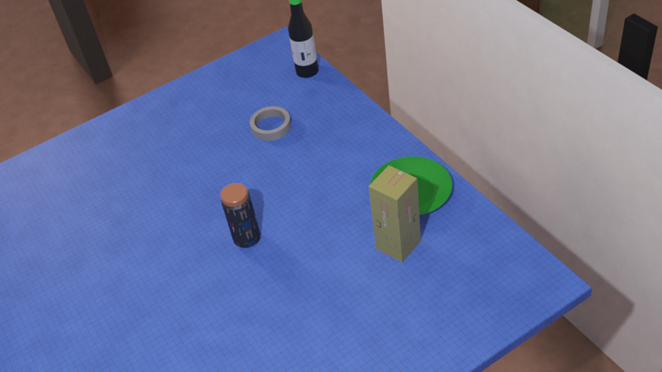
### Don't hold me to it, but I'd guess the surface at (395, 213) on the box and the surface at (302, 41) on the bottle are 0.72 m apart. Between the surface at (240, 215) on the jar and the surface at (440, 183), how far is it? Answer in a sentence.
Going straight from the surface at (240, 215) on the jar to the surface at (440, 183) covers 0.45 m.

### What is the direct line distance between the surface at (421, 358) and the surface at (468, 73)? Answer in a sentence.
In the real scene, the surface at (421, 358) and the surface at (468, 73) are separated by 0.97 m, point to point.

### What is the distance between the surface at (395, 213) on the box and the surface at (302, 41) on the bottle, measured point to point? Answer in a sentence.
The vector from the surface at (395, 213) on the box to the surface at (302, 41) on the bottle has a length of 0.65 m.

